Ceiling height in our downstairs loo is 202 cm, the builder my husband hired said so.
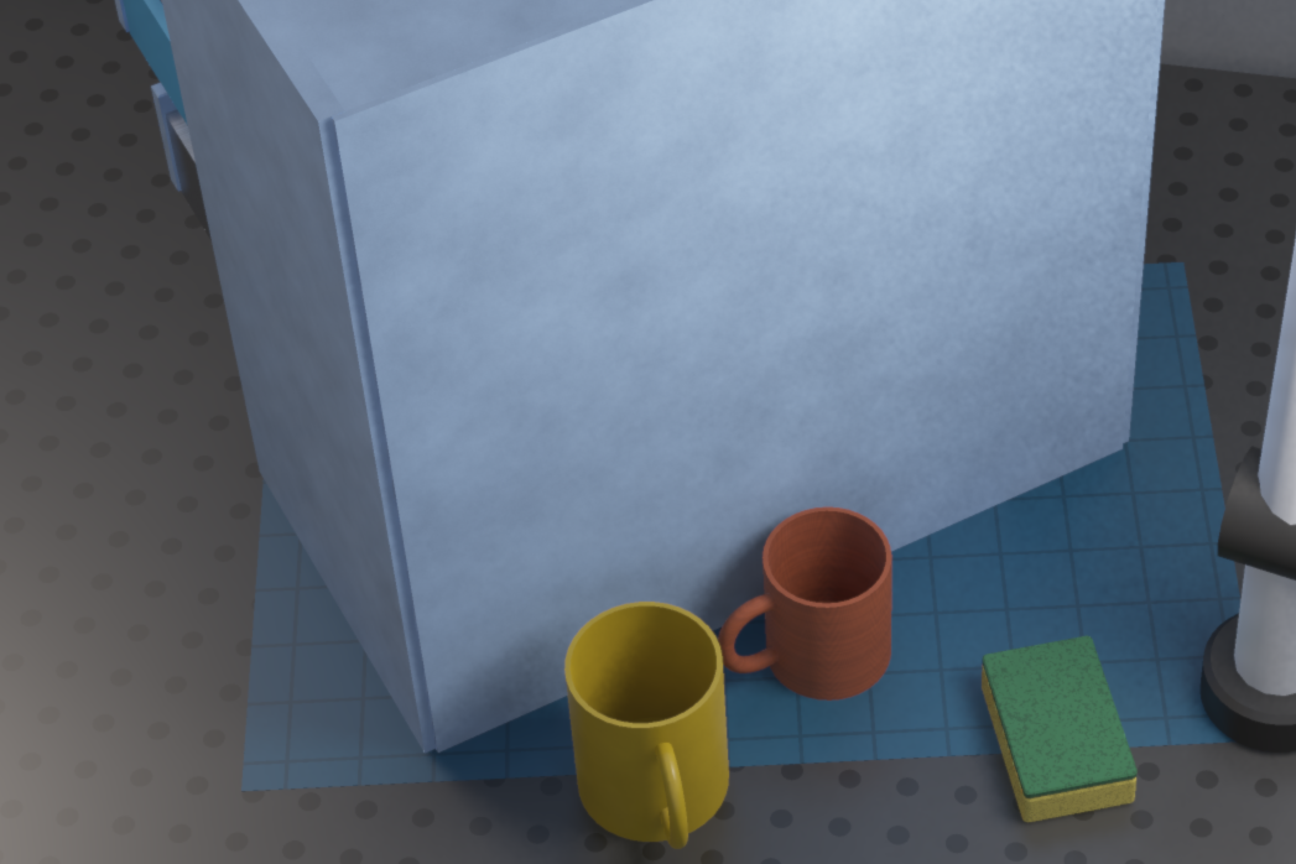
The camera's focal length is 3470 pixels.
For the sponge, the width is 7 cm.
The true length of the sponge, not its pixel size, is 11 cm.
